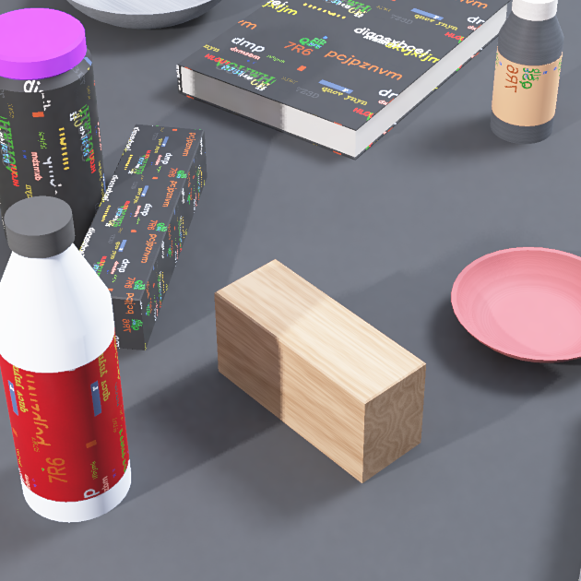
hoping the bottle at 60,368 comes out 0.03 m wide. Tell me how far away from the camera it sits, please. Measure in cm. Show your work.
Actual size ≈ 5.4 cm
Endpoints: (0, 366), (116, 351)
Size in pixels = √((116 - 0)² + (366 - 351)²) = 117 px
Focal length ≈ 1450 px
Distance from the camera = focal length × actual size / size in pixels = 1450 × 5.4 / 117 = 66.9 cm
